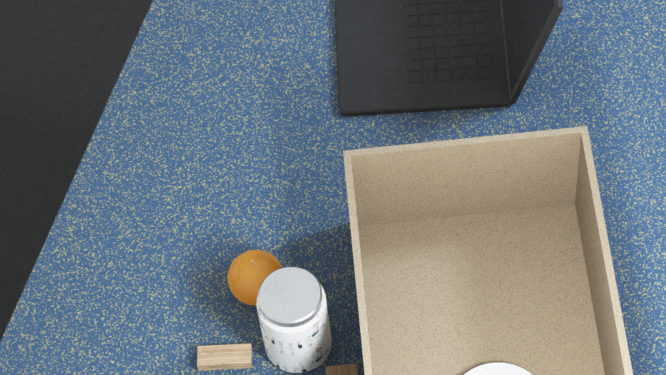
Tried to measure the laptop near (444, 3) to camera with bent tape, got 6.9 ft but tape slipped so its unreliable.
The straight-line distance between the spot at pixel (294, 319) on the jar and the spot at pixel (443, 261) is 0.9 ft.
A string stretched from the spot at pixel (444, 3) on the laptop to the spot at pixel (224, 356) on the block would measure 2 ft.
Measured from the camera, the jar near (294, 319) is 7.2 ft away.
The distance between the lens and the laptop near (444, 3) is 8.4 ft.
